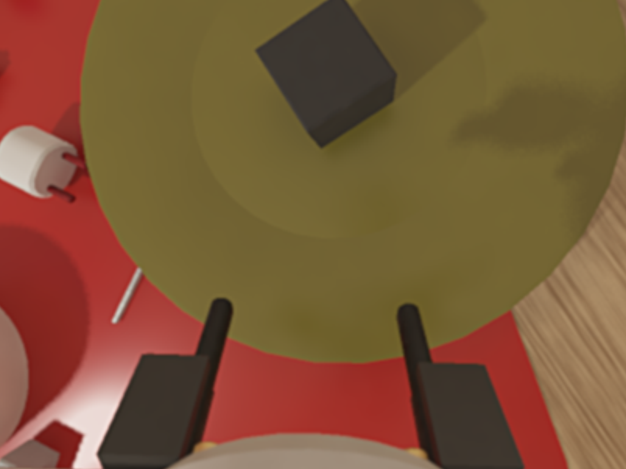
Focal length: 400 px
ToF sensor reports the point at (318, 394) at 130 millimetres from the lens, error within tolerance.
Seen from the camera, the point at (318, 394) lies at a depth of 130 millimetres.
